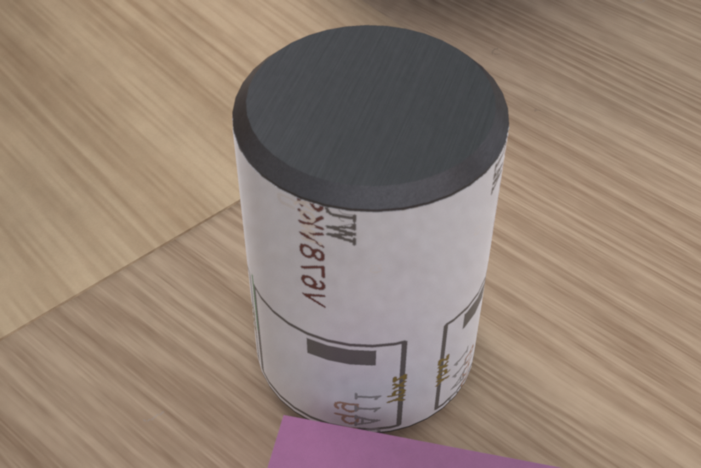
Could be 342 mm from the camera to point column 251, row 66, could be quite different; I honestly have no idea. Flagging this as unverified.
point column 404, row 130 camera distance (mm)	259
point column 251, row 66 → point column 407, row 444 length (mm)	219
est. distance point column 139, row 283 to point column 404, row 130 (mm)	148
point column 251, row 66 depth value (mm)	452
